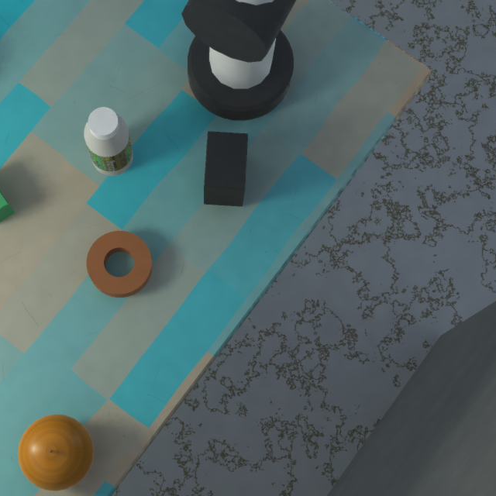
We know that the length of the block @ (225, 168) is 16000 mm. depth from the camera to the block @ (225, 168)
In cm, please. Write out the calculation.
16000 mm can't be right, so I'll go by the picture.
Physical size ≈ 7.9 cm
Edge pixels: (223, 204), (227, 132)
Apparent size = √((227 - 223)² + (204 - 132)²) = 72 px
Focal length ≈ 980 px
Depth = focal length × physical size / apparent size = 980 × 7.9 / 72 = 107.5 cm
